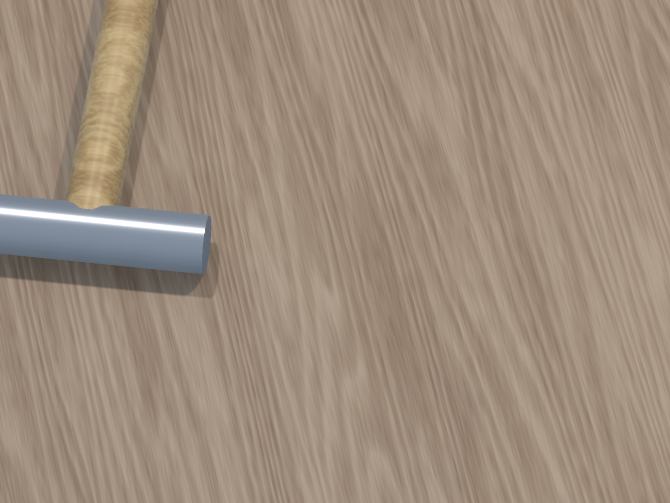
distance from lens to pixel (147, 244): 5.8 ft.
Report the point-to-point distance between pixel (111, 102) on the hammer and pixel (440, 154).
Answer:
0.5 ft.
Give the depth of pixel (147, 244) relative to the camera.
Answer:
5.8 ft.
